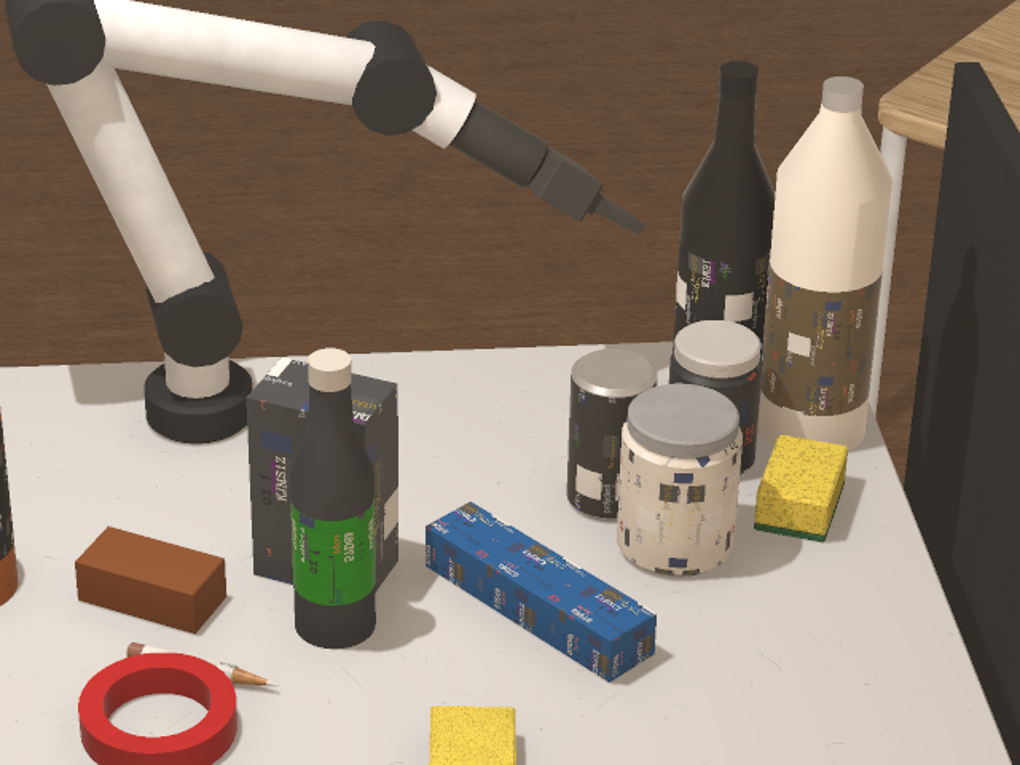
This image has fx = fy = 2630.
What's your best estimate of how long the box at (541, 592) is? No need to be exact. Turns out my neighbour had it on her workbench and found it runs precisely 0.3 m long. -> 0.3 m.
